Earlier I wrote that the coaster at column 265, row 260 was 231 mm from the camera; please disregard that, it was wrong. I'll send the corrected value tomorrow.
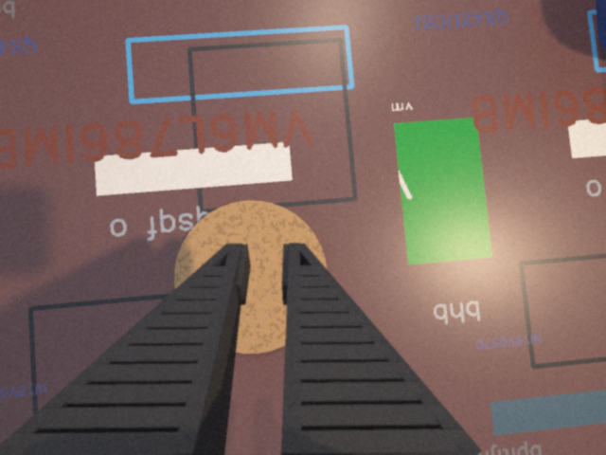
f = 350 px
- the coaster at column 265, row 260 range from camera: 197 mm.
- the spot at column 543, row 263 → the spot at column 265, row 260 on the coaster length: 166 mm.
